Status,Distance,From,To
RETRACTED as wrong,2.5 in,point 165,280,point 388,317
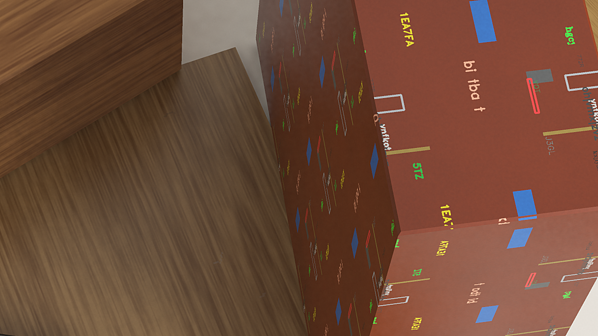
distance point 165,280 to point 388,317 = 6.8 in
